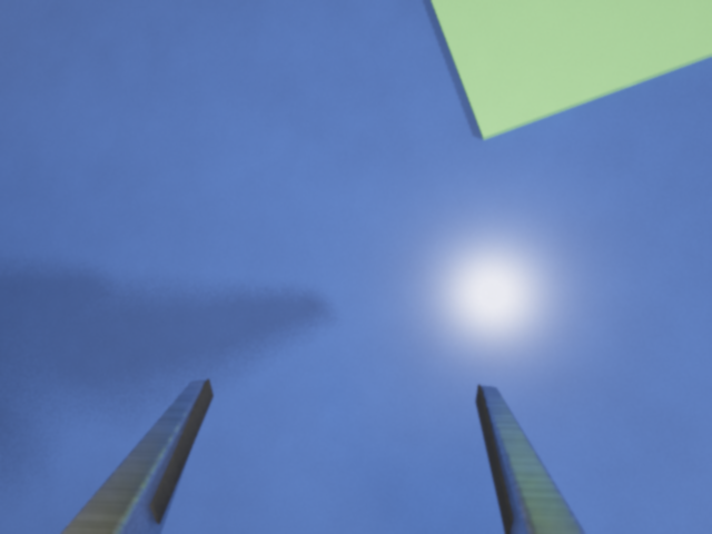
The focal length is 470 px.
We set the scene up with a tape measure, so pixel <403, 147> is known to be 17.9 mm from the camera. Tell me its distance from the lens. That 17.9 mm doesn't fit this picture. I'd estimate 17.9 cm.
